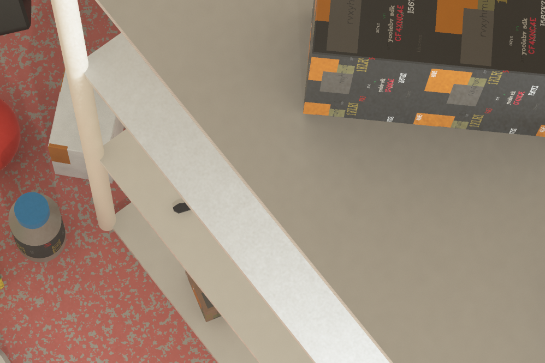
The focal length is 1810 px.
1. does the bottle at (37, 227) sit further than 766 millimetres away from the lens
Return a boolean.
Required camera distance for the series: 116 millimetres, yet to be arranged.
true
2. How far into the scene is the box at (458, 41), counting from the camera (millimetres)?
969
